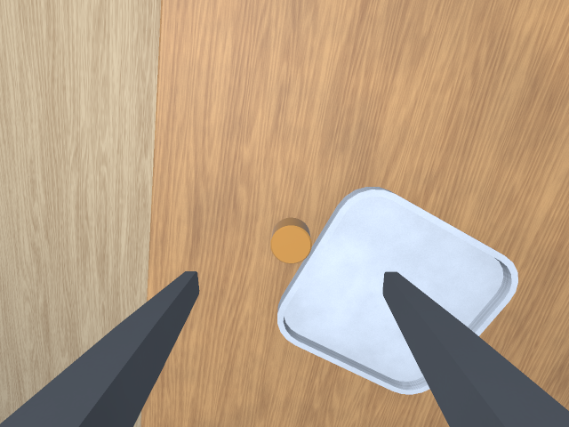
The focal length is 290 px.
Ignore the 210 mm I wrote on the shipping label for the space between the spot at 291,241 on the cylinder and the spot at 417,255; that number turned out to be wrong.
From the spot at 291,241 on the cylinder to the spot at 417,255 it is 106 mm.
